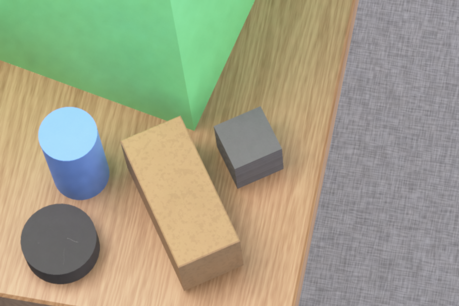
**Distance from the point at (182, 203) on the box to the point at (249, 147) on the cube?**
about 0.06 m

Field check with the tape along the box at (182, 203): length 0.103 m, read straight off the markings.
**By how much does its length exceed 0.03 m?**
0.073 m

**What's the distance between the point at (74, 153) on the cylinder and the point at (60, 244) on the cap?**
about 0.064 m

